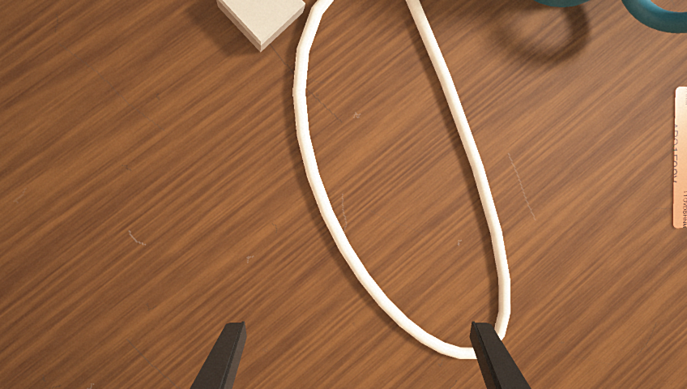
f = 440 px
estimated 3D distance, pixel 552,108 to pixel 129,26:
8.8 inches.
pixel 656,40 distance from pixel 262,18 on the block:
9.1 inches.
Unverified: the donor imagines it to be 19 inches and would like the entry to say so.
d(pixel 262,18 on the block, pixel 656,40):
9.1 inches.
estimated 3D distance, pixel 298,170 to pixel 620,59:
7.8 inches.
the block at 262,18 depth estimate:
7.9 inches.
